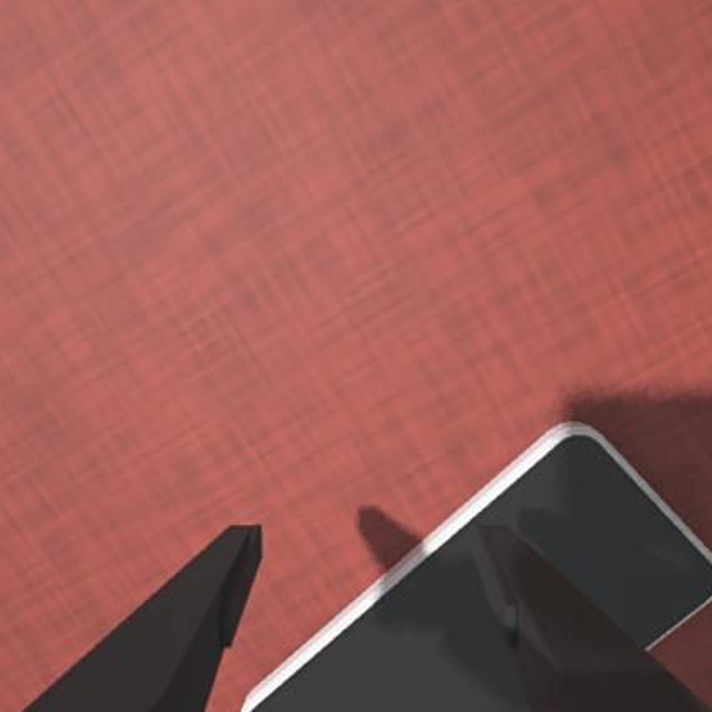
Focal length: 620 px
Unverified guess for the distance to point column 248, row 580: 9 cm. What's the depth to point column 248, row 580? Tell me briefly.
Relative to the camera, point column 248, row 580 sits at a depth of 11 cm.
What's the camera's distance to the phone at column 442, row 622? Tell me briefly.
The camera sees the phone at column 442, row 622 at a depth of 18 cm.
